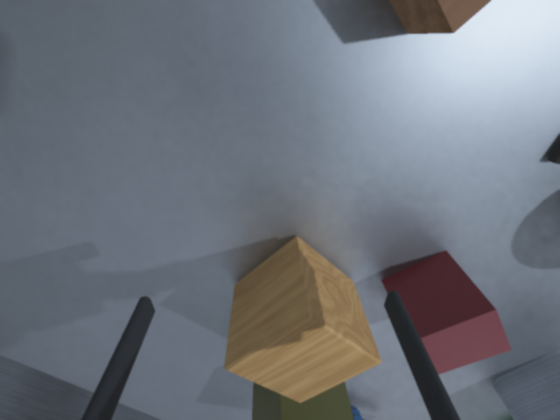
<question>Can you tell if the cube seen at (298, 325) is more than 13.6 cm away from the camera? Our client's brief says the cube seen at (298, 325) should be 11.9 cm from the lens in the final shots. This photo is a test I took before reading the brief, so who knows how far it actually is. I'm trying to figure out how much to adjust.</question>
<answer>no</answer>
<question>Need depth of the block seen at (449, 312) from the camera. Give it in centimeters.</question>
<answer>13.5 cm</answer>
